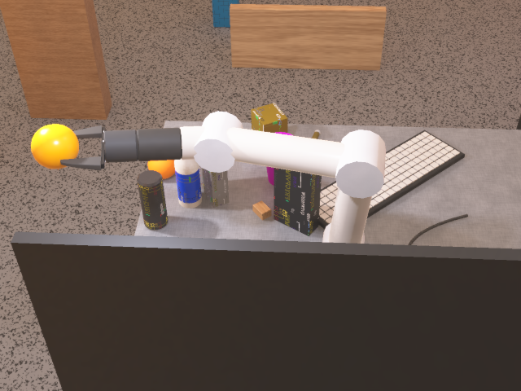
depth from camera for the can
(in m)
1.5 m.
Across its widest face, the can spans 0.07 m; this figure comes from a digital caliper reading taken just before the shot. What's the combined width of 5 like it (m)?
0.35 m.
